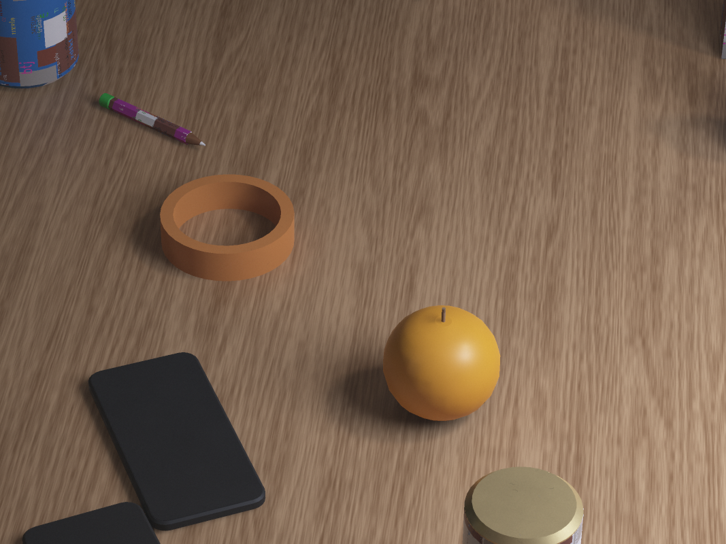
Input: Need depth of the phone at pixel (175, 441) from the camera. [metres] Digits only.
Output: 1.56
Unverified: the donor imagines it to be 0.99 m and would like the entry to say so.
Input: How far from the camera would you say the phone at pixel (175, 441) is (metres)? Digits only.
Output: 1.56
